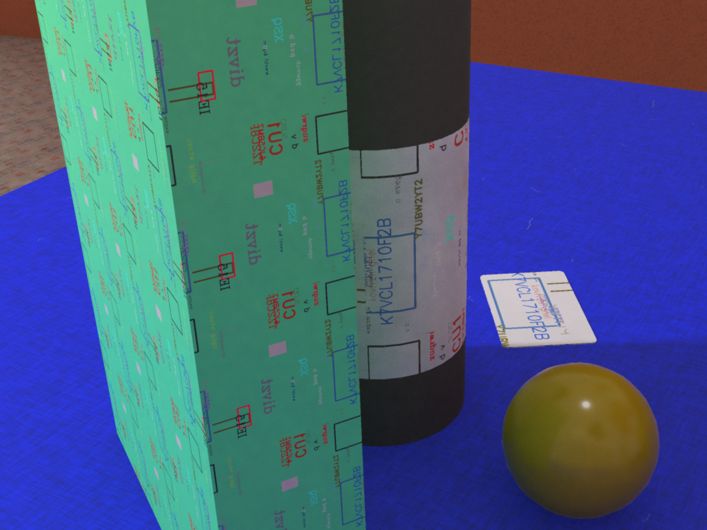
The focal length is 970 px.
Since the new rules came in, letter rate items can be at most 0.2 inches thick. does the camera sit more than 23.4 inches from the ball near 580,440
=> No.
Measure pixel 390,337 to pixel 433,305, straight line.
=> 1 inch.
